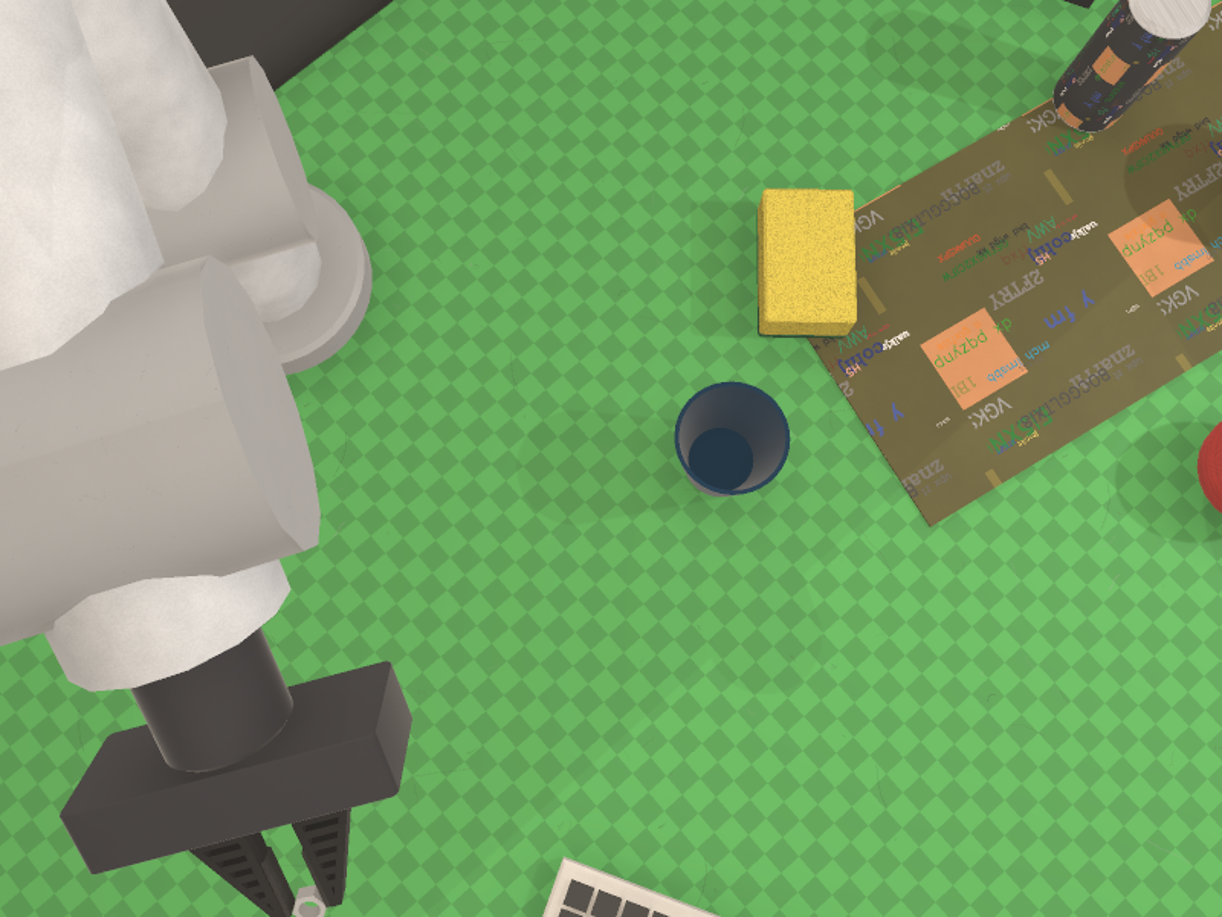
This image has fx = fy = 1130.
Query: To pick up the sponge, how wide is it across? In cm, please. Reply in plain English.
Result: 6.7 cm, roughly.
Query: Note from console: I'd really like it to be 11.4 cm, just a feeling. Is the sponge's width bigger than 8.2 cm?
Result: no
